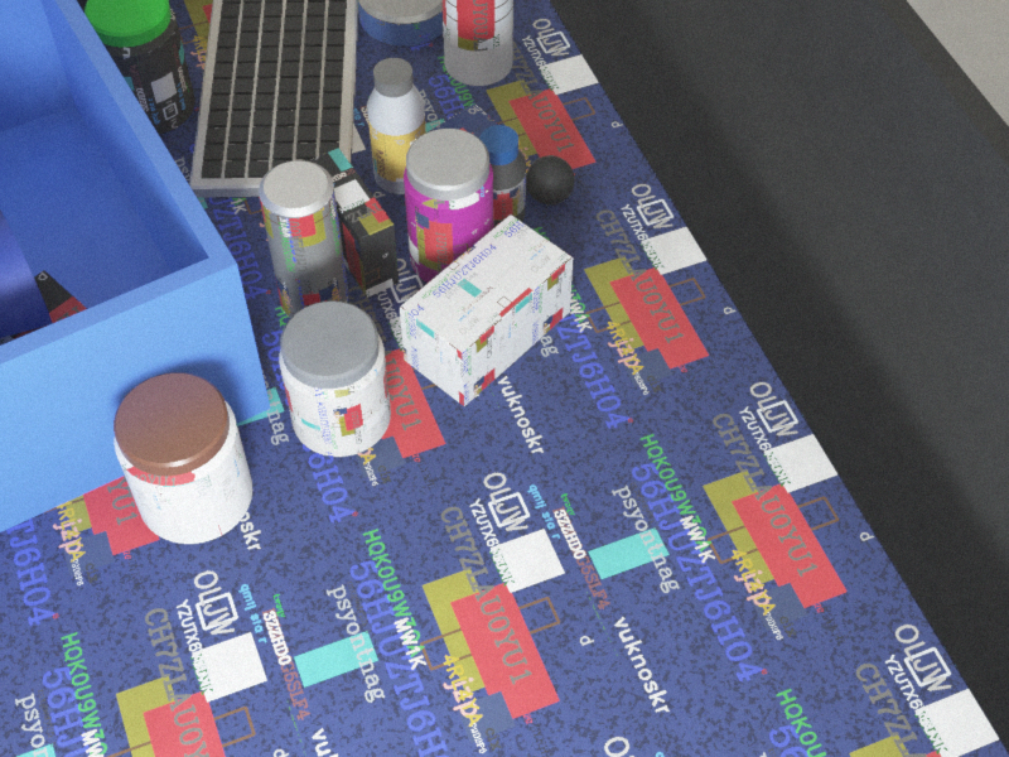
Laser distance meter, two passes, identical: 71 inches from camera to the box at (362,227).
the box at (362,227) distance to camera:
71 inches
